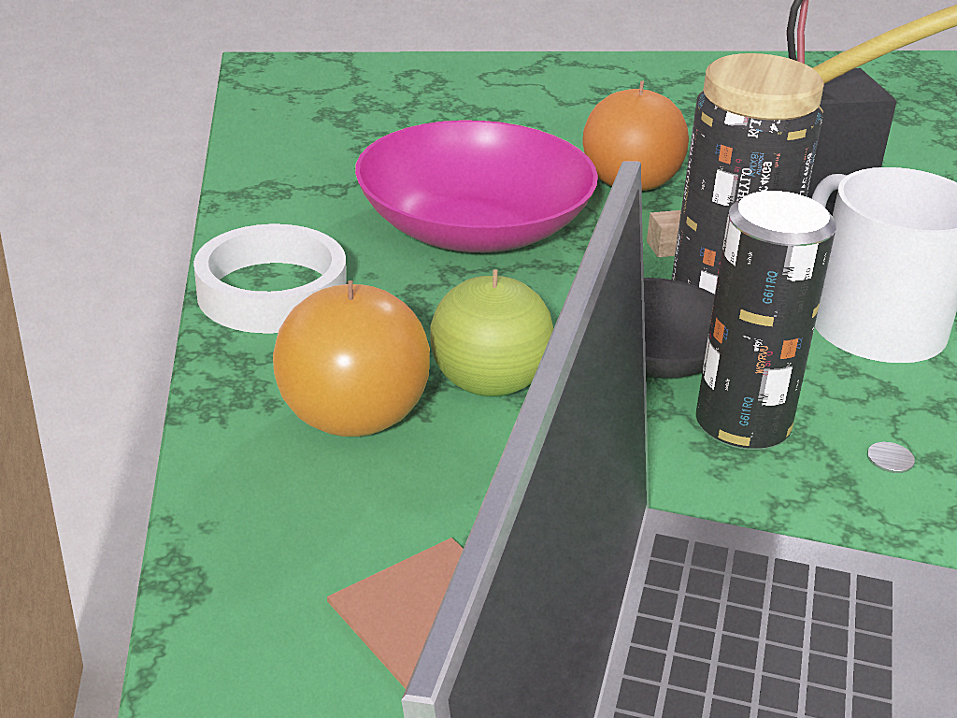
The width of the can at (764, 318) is 0.05 m.
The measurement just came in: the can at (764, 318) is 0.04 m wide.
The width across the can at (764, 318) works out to 0.04 m.
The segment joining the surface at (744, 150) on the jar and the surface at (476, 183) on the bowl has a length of 0.19 m.
